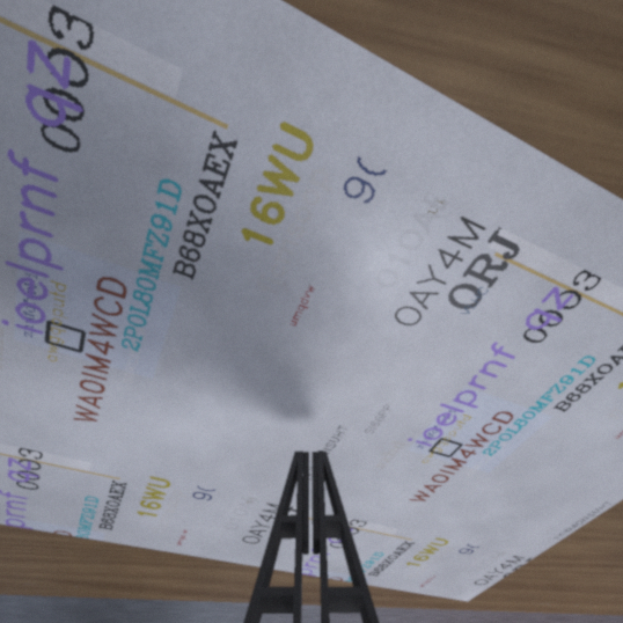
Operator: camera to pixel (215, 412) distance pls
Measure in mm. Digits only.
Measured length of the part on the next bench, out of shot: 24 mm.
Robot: 127
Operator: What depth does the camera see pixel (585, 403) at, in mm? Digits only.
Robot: 132
